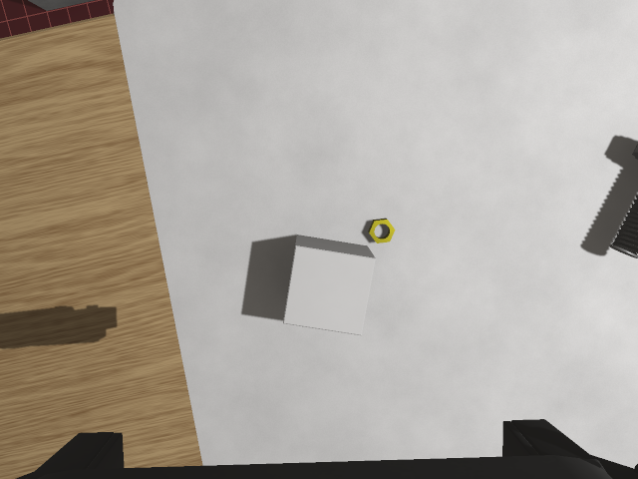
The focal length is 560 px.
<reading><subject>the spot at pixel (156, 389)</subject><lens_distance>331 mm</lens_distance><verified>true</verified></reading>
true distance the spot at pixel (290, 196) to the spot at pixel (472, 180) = 102 mm
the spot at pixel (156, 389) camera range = 331 mm
